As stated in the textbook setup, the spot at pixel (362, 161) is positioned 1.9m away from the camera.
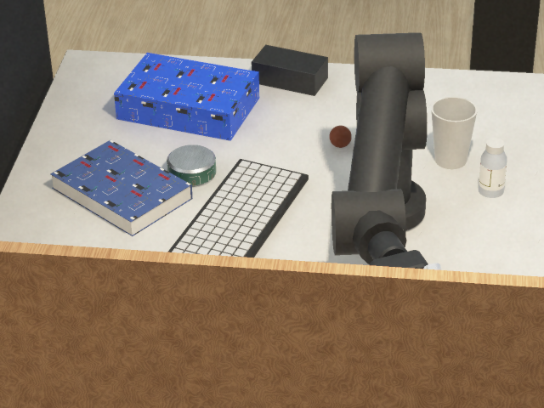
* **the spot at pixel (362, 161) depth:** 1.9m
